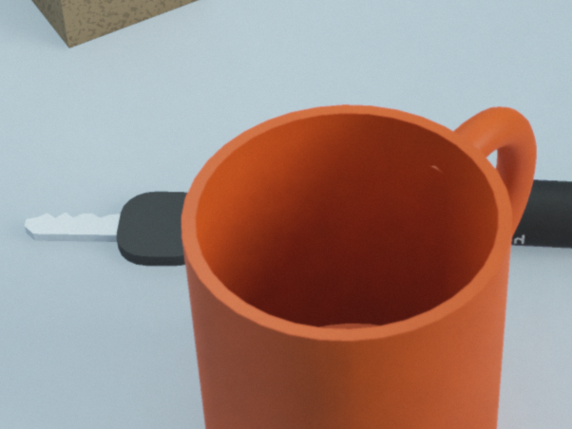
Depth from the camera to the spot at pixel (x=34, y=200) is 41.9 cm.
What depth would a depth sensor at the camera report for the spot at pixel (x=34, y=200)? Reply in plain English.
In camera coordinates, the spot at pixel (x=34, y=200) has a depth of 41.9 cm.

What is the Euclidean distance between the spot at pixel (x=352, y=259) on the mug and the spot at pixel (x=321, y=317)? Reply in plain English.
Straight-line distance, the spot at pixel (x=352, y=259) on the mug to the spot at pixel (x=321, y=317): 2 cm.

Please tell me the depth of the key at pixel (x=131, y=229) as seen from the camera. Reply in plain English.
The distance between the lens and the key at pixel (x=131, y=229) is 40.6 cm.

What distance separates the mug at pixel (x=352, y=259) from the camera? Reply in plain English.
The mug at pixel (x=352, y=259) is at a depth of 36.5 cm.

